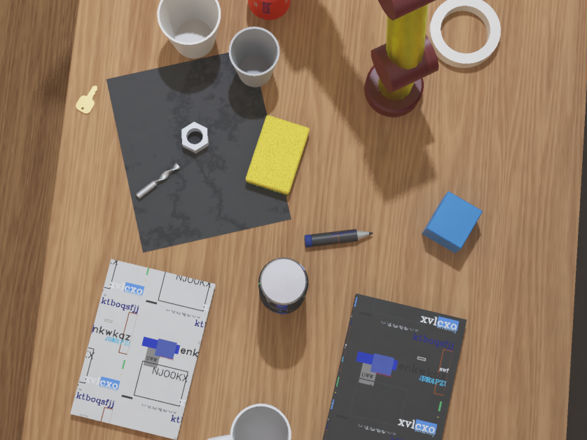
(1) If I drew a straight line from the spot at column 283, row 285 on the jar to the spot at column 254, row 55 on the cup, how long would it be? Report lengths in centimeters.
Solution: 40 centimeters
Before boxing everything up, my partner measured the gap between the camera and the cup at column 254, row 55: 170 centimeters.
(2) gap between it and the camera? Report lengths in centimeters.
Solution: 170 centimeters
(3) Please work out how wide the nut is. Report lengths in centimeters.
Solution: 4 centimeters
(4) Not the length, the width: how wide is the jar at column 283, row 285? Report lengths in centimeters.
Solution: 6 centimeters
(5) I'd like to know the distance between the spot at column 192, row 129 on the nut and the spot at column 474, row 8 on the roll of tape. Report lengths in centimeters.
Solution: 46 centimeters
